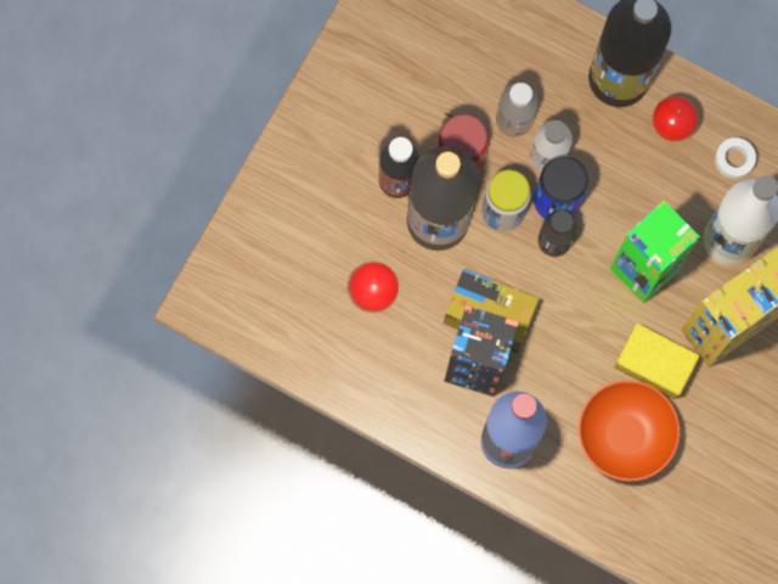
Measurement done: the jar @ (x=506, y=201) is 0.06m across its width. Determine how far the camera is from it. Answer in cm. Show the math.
True size = 6.0 cm (your figure)
Opposite edges: (485, 195), (527, 206)
Size in pixels = √((527 − 485)² + (206 − 195)²) = 43 px
Focal length ≈ 2570 px
Depth = focal length × true size / size in pixels = 2570 × 6.0 / 43 = 358.6 cm
